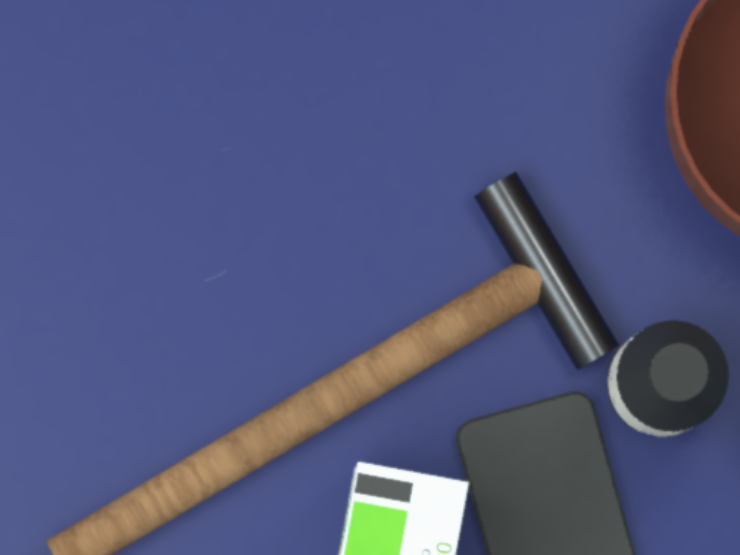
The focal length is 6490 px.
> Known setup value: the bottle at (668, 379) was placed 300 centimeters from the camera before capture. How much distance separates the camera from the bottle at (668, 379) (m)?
3
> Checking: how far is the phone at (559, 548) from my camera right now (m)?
3.13
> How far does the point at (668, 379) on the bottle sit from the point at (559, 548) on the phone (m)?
0.16
